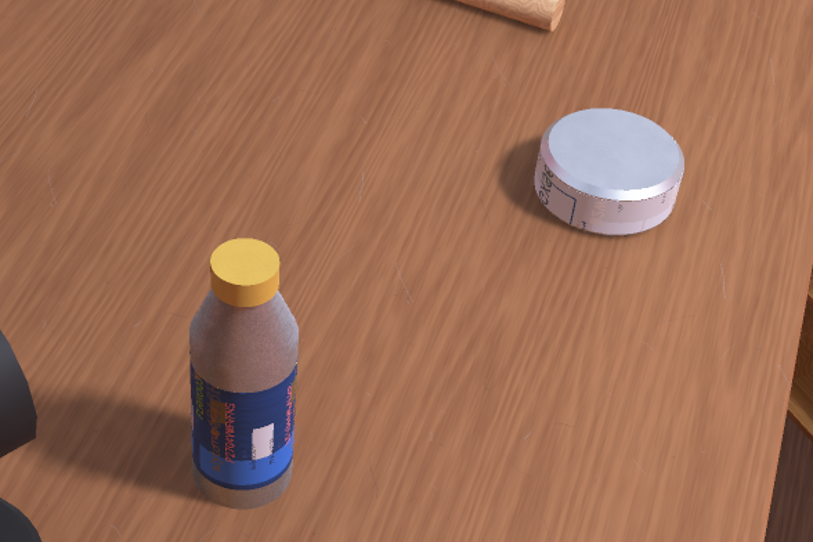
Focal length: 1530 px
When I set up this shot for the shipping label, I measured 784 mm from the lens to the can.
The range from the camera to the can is 784 mm.
